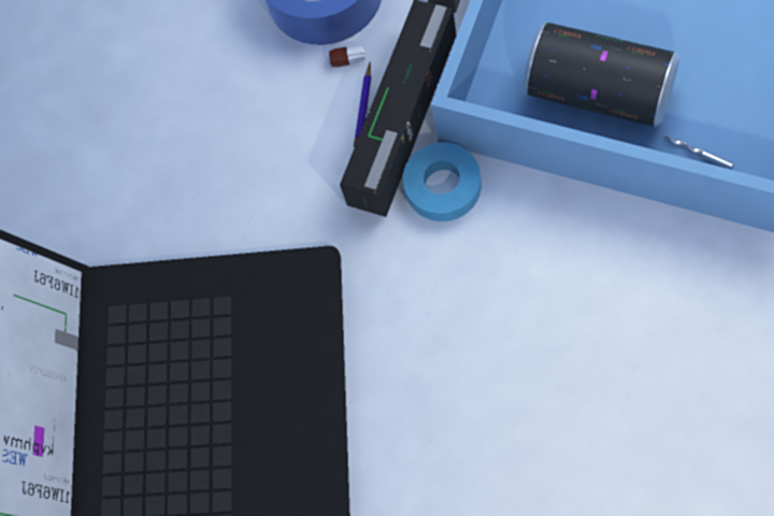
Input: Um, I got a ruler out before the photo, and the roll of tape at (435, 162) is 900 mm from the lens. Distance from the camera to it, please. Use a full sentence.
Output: The distance from the camera to the roll of tape at (435, 162) is 900 mm.
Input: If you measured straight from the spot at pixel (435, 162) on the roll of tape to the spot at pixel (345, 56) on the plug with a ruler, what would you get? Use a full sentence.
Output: Going straight from the spot at pixel (435, 162) on the roll of tape to the spot at pixel (345, 56) on the plug covers 114 mm.
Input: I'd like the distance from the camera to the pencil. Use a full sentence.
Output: The distance between the lens and the pencil is 935 mm.
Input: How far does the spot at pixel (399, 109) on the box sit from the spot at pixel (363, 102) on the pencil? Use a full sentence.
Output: The segment joining the spot at pixel (363, 102) on the pencil and the spot at pixel (399, 109) on the box has a length of 50 mm.
